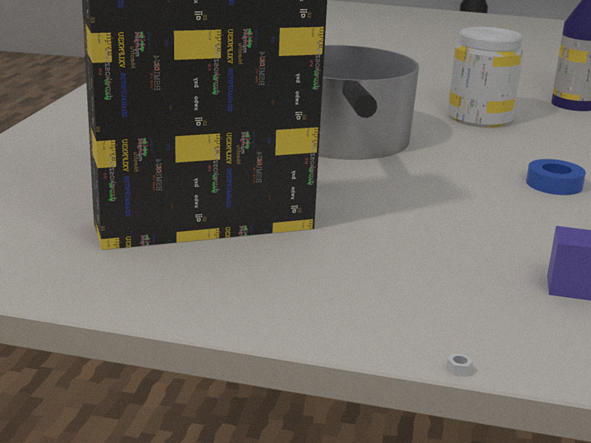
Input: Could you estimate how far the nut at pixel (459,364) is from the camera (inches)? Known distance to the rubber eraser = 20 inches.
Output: 25.4 inches
